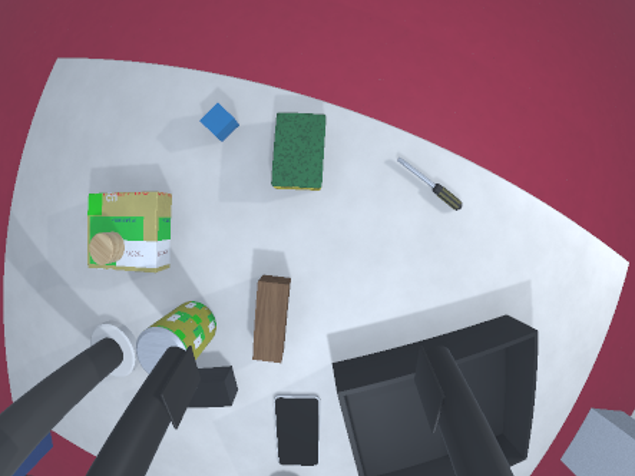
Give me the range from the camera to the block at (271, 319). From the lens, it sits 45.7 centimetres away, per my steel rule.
45.7 centimetres
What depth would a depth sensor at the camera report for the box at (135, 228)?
44.5 centimetres
